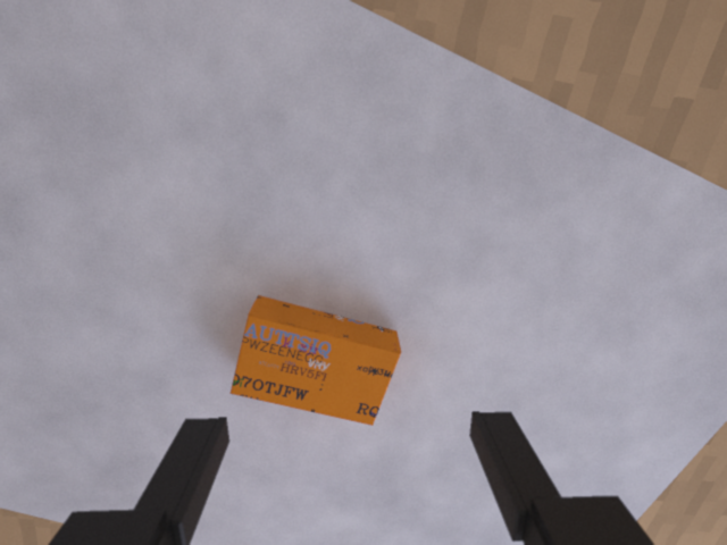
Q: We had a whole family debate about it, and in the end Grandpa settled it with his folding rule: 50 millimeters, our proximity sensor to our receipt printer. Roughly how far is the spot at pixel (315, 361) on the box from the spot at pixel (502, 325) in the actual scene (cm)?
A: 9.7 cm
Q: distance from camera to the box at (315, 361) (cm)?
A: 18.9 cm
